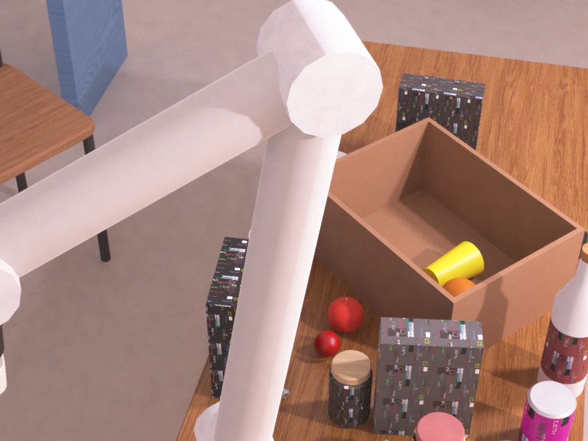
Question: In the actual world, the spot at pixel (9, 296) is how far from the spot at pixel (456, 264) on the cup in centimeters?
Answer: ~97.6 cm

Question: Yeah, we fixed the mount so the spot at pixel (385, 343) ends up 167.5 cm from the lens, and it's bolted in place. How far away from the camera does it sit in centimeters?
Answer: 167.5 cm

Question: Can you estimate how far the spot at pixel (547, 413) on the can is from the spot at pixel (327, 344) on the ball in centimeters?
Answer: ~40 cm

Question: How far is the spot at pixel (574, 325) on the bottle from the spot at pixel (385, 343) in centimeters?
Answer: ~31.6 cm

